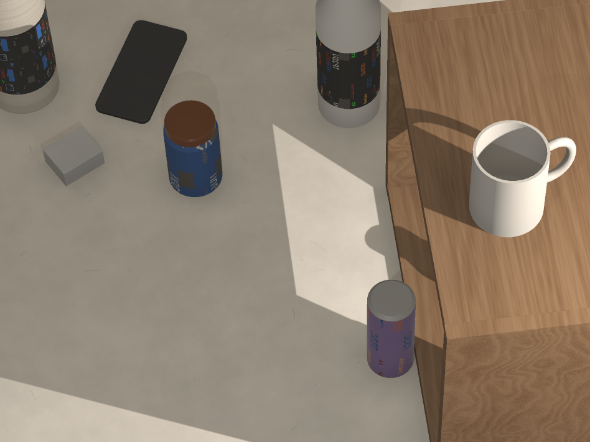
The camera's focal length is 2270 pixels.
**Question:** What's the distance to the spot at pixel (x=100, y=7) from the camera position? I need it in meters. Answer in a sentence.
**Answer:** The camera sees the spot at pixel (x=100, y=7) at a depth of 2.87 meters.

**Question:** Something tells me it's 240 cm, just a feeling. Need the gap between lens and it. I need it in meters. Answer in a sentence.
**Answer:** The distance between the lens and the spot at pixel (x=100, y=7) is 2.87 meters.

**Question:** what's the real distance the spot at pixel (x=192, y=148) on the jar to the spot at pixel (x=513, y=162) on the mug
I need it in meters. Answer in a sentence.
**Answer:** The spot at pixel (x=192, y=148) on the jar and the spot at pixel (x=513, y=162) on the mug are 0.47 meters apart.

